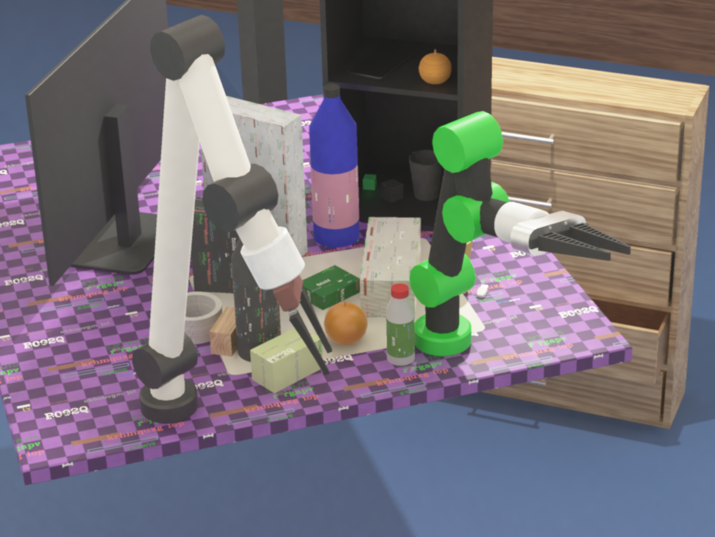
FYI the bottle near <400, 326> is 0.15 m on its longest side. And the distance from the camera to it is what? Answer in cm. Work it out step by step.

Actual span = 15.0 cm, as given
Endpoints: (400, 283), (400, 365)
Span in the image = 365 - 283 = 82 px
Focal length ≈ 1800 px
Depth = focal length · actual span / span in the image = 1800 · 15.0 / 82 = 329.3 cm
